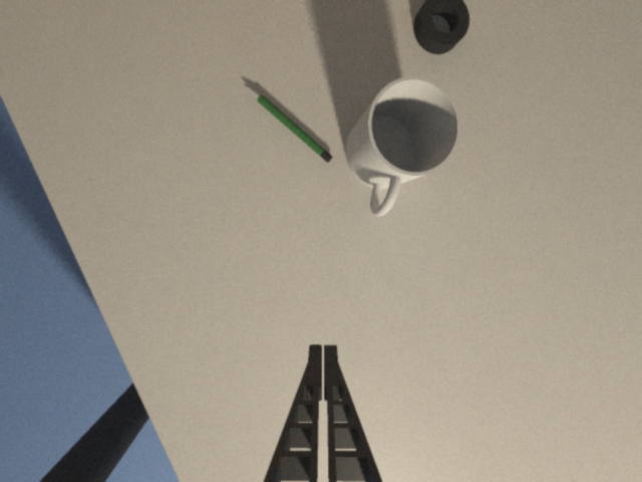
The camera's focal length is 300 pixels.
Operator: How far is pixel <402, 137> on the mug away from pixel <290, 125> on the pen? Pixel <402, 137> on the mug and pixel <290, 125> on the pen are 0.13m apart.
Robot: 0.13m
